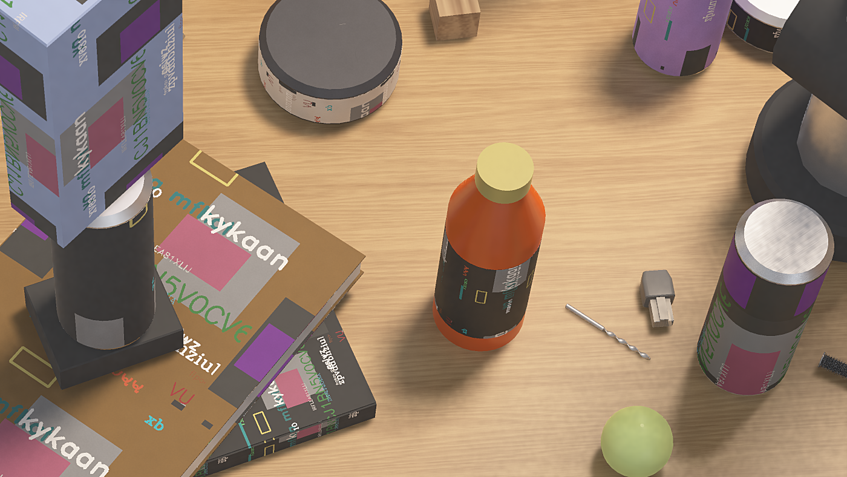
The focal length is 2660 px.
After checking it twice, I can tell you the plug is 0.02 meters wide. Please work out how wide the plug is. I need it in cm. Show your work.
Real span = 2.0 cm (given)
There's nothing to calculate: the width is 2.0 cm.
